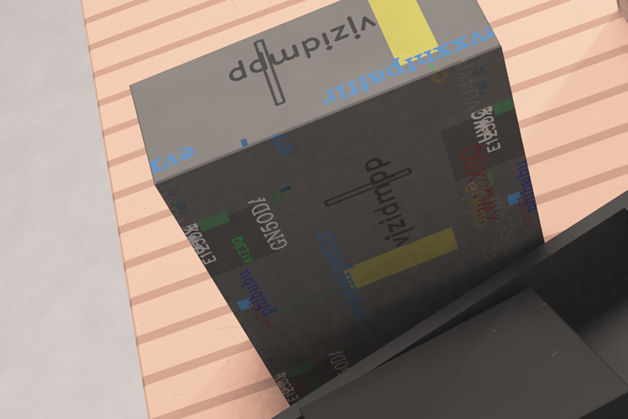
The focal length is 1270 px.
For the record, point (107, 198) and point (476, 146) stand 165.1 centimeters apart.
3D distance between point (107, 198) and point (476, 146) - 165.1 centimeters.
